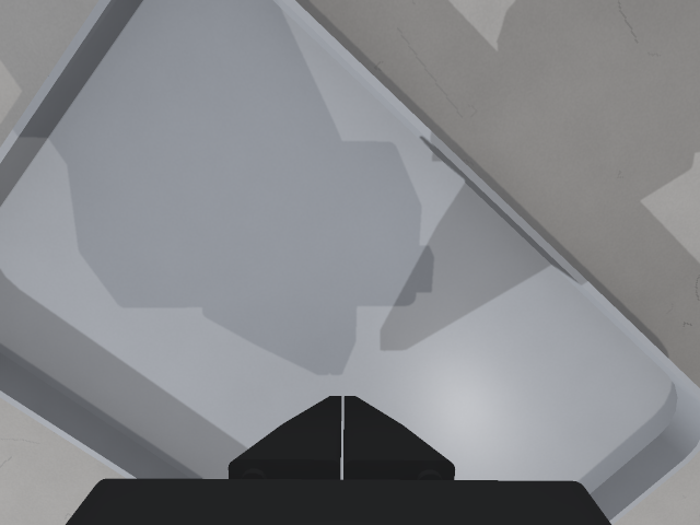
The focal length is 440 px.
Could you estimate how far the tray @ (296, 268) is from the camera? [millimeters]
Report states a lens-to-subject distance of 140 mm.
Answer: 140 mm.
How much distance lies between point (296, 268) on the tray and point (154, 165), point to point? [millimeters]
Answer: 52 mm.
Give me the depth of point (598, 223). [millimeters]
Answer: 142 mm.
